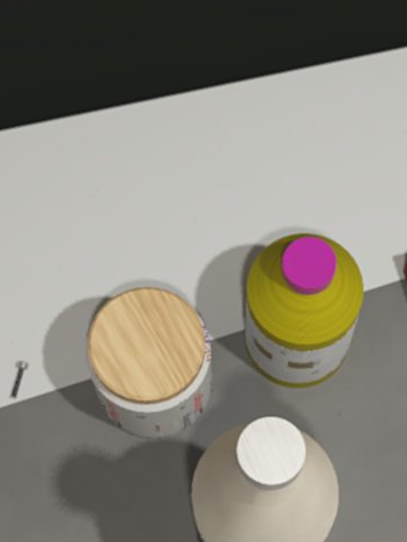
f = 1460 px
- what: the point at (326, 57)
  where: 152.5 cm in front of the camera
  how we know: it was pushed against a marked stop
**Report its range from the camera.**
The stated value is 152.5 cm.

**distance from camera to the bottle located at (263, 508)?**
Depth: 69.8 cm.

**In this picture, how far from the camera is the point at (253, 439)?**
The depth is 64.4 cm.

